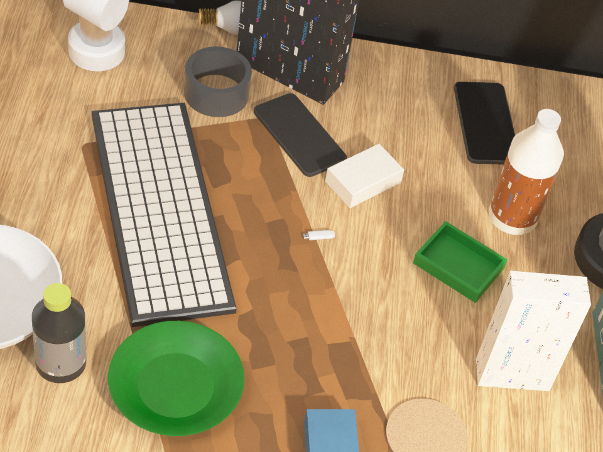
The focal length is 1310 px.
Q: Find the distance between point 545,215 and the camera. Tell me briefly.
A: Approximately 1.79 m.
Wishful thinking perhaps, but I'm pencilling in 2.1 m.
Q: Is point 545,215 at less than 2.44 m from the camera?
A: yes
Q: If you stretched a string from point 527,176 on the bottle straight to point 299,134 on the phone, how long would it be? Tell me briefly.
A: About 0.34 m, straight-line.
